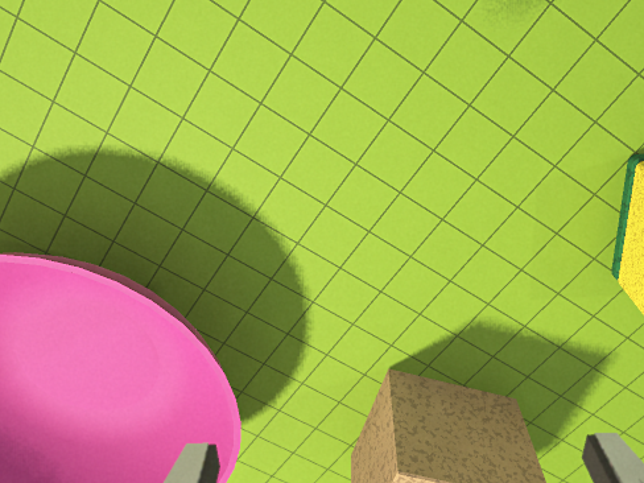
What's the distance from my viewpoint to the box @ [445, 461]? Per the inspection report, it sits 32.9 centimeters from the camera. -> 32.9 centimeters from the camera.
